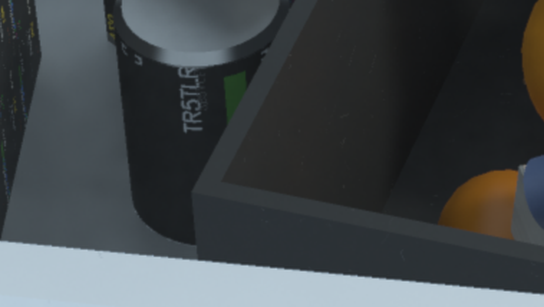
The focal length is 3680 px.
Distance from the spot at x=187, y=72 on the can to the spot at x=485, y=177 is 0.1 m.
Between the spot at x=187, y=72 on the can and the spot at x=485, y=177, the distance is 0.1 m.
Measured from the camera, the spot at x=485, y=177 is 1.16 m away.
